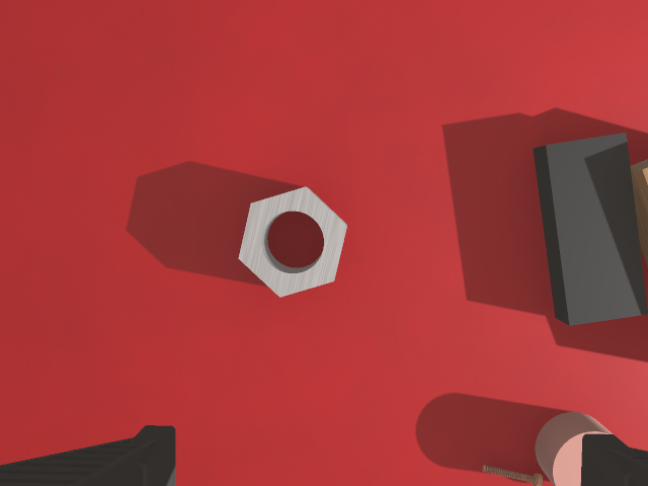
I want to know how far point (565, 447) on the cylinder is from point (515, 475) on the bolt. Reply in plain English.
~3 cm
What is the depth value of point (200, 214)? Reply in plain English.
About 26.8 cm from the camera.
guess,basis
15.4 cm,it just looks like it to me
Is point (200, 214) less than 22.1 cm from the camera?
No
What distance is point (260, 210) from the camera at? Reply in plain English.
Its depth is about 24.7 cm.
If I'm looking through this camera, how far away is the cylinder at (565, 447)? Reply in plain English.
Somewhere near 24.7 cm.
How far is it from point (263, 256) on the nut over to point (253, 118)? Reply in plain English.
It comes to 6 cm.
